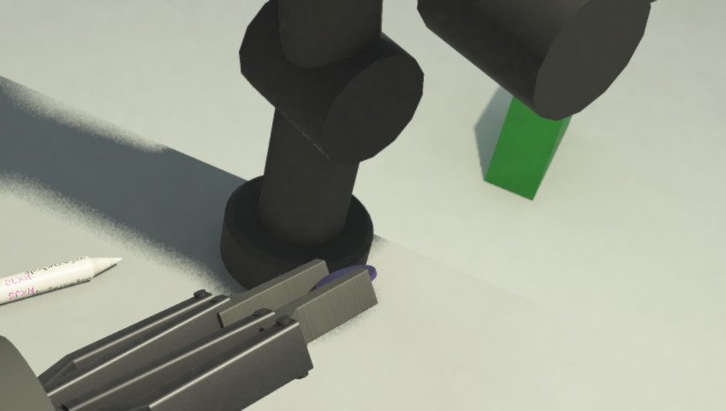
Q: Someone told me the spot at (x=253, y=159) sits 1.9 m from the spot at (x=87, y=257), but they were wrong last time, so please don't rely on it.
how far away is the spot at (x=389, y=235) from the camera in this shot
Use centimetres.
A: 209.6
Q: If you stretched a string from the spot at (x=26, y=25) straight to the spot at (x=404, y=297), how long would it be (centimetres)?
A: 192.1
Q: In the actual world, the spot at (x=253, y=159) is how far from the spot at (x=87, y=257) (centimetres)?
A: 156
